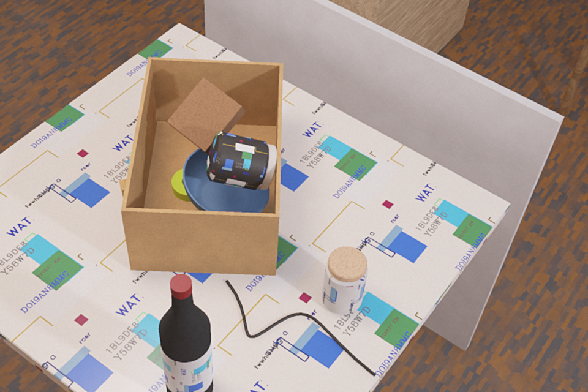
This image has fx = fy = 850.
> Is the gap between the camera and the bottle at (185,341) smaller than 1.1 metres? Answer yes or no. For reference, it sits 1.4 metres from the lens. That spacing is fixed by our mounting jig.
no
